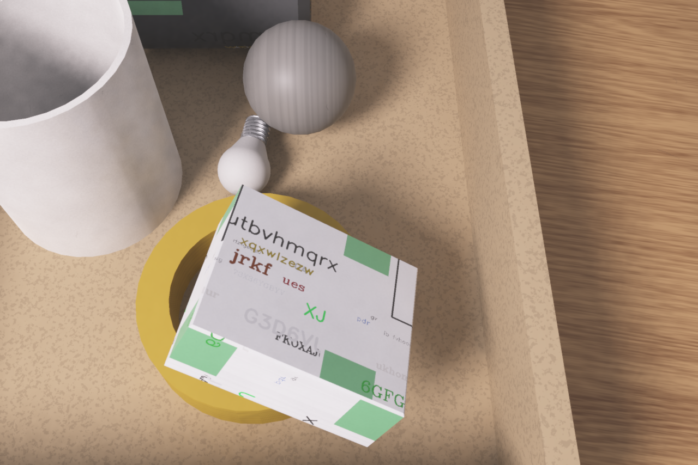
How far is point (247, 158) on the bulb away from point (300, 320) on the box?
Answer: Roughly 0.121 m
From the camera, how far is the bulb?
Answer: Roughly 0.355 m
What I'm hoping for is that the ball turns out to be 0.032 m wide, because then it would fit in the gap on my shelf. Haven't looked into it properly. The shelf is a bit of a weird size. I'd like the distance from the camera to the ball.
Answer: Roughly 0.338 m
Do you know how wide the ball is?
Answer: Roughly 0.055 m
